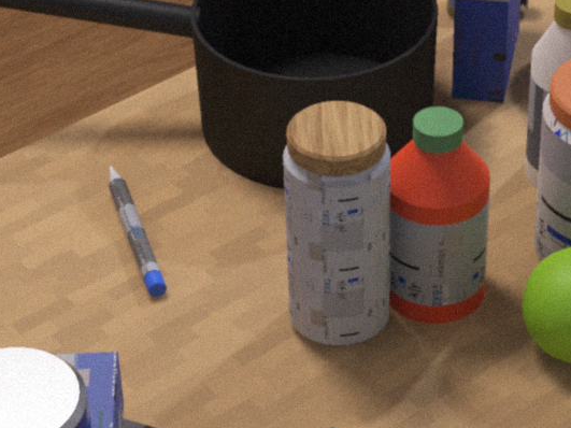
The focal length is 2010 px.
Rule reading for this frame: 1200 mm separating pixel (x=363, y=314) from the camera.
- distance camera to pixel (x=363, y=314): 1200 mm
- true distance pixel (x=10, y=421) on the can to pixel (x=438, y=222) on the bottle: 296 mm
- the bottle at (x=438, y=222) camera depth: 1182 mm
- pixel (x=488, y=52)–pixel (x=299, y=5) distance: 143 mm
